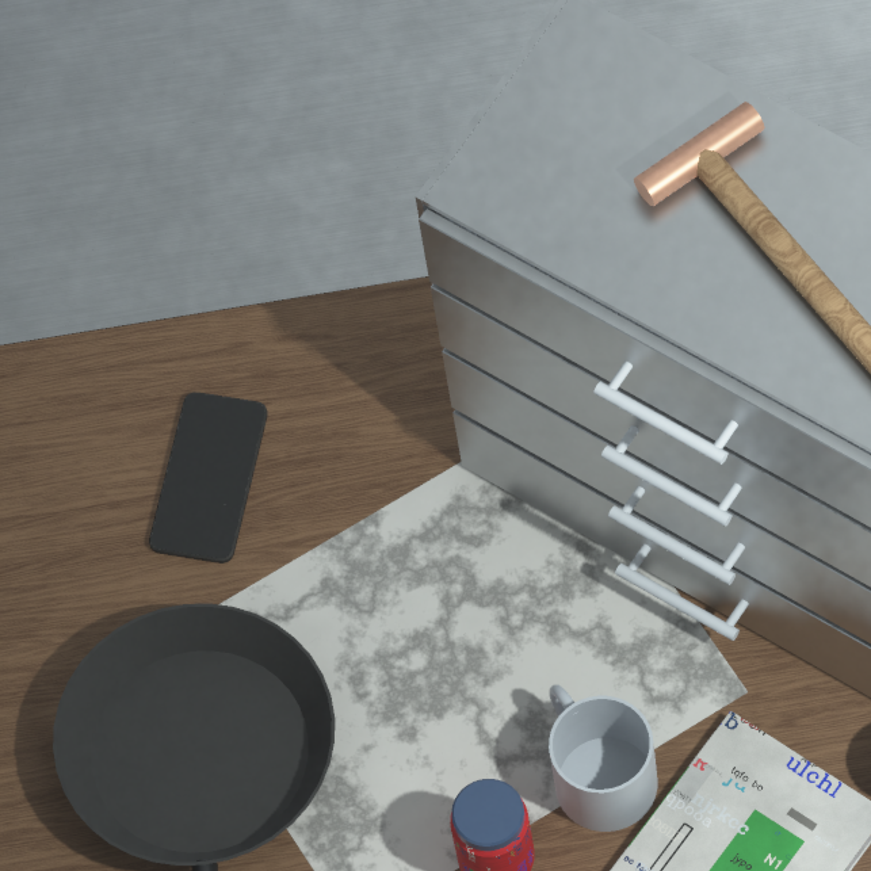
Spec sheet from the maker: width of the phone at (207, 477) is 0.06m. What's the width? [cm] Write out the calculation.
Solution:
True size: about 6.0 cm (your figure)
There's nothing to calculate: the width is 6.0 cm.
